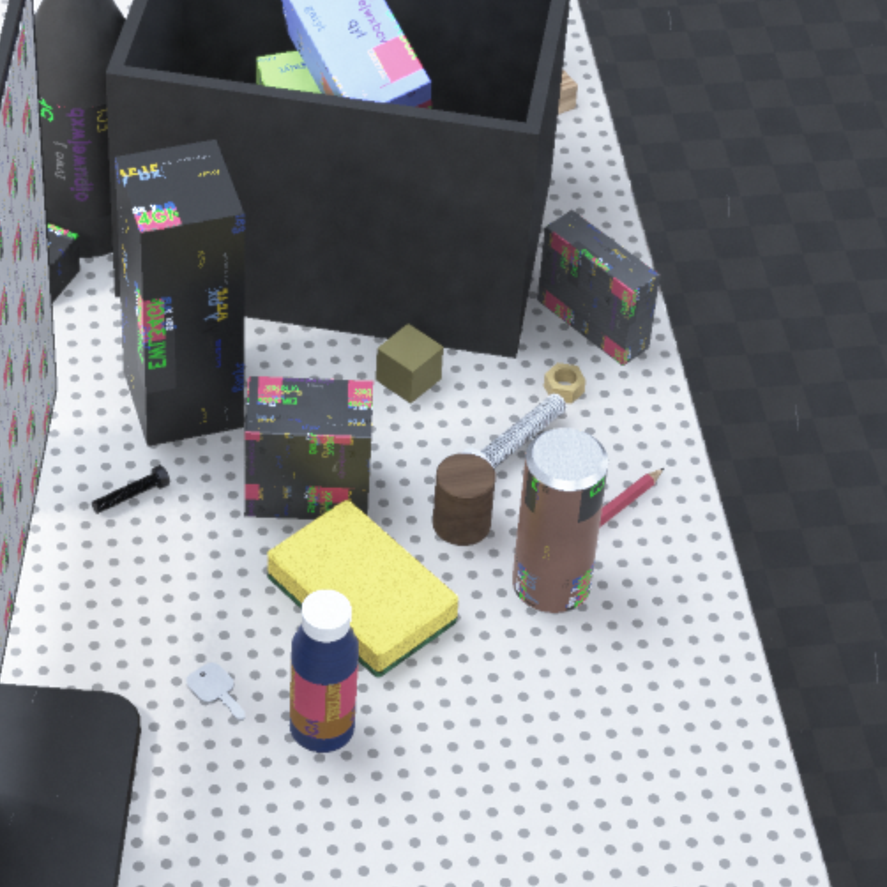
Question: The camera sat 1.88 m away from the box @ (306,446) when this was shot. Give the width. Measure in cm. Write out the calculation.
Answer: Distance from the camera ≈ 188.0 cm (your figure)
Edge pixels: (244, 446), (369, 451)
Span in the image = √((369 − 244)² + (451 − 446)²) = 125 px
Focal length ≈ 2820 px
Real span = distance from the camera × span in the image ÷ focal length = 188.0 × 125 ÷ 2820 = 8.3 cm
